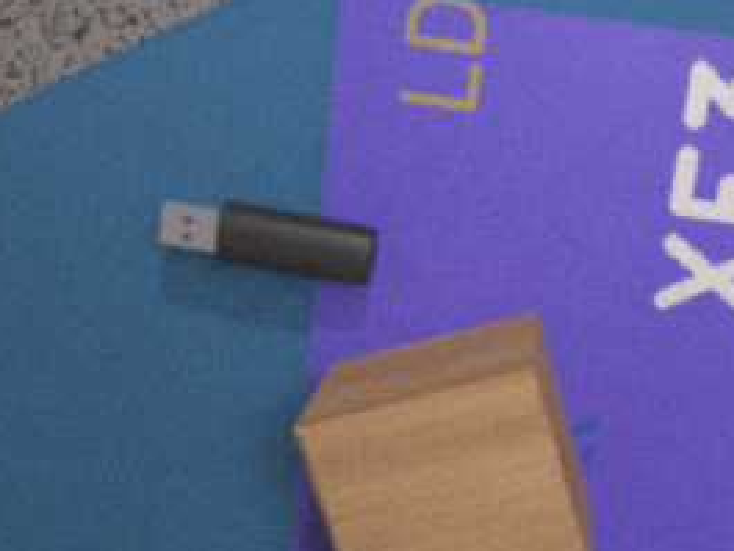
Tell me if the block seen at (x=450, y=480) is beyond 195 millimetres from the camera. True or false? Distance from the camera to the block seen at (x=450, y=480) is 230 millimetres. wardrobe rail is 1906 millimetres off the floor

true

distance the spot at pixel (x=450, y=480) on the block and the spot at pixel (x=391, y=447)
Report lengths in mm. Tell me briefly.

Straight line: 13 millimetres.

